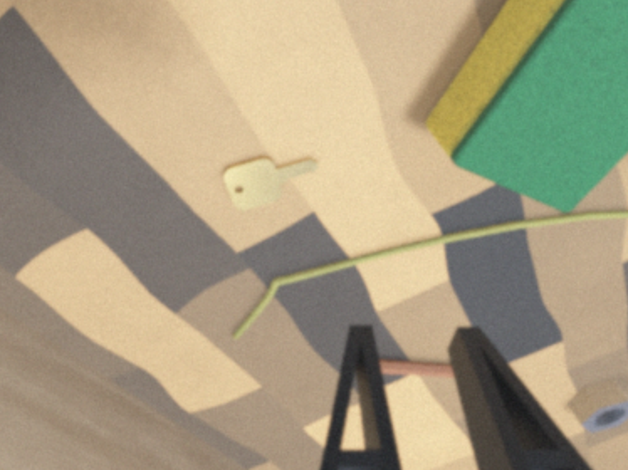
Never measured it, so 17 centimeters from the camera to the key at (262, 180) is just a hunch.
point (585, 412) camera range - 39.6 centimeters
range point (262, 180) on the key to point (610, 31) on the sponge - 13.7 centimeters
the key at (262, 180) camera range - 22.9 centimeters
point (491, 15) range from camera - 20.8 centimeters
